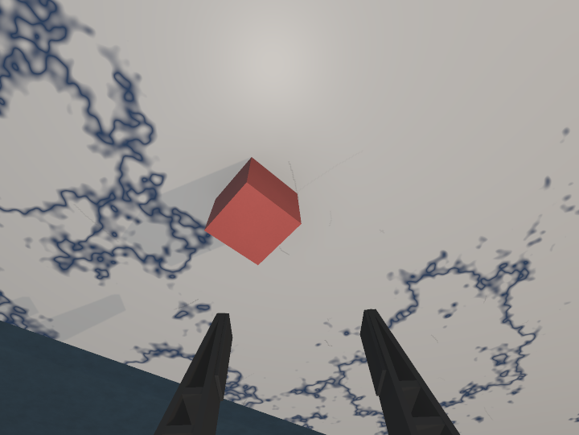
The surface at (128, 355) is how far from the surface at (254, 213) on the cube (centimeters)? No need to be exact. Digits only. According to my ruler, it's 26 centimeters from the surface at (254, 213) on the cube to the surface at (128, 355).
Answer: 26
